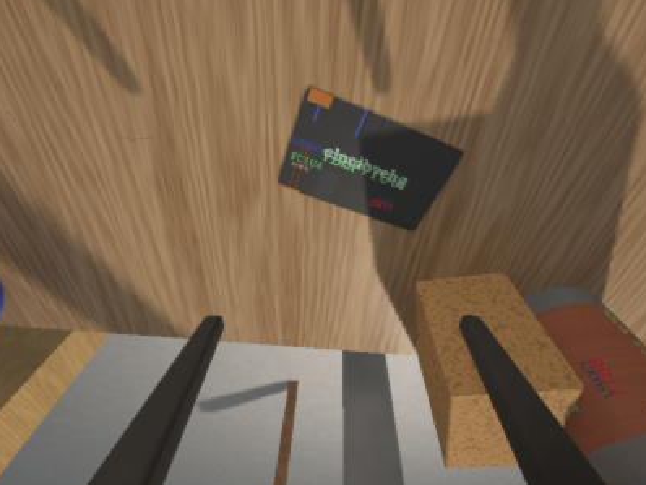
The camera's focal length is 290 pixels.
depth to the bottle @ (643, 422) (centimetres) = 13.4
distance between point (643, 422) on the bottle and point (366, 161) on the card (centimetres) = 17.4
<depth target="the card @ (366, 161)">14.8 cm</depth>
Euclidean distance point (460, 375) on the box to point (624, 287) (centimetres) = 14.8
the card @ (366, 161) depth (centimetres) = 14.8
